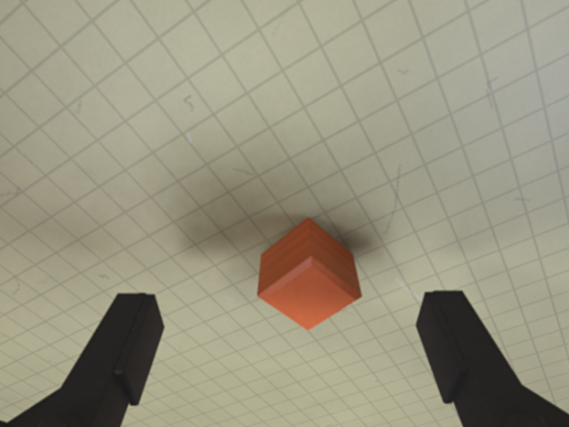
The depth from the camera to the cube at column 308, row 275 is 0.102 m.
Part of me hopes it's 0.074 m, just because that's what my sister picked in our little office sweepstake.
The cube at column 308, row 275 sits 0.102 m from the camera.
